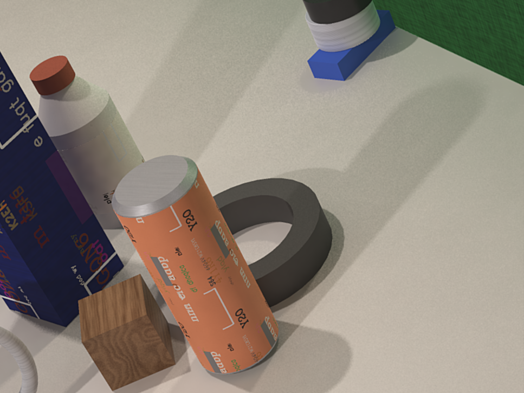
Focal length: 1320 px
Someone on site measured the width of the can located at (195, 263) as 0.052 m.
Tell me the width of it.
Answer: 0.052 m
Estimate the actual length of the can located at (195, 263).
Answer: 0.14 m.
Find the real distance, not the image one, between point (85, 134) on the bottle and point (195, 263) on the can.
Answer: Straight line: 0.223 m.
